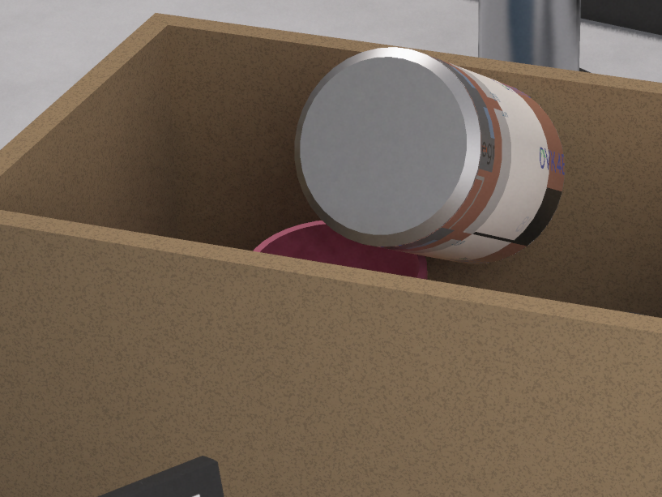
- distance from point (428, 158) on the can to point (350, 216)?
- About 37 mm.
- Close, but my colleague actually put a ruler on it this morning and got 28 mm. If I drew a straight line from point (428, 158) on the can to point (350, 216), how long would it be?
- 28 mm.
